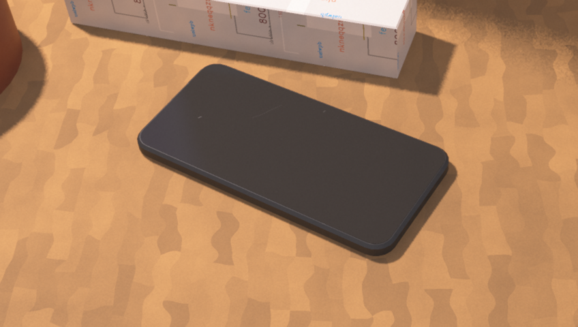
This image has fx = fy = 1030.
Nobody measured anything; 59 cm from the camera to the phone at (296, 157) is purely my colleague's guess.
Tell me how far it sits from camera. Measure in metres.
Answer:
approximately 0.515 m
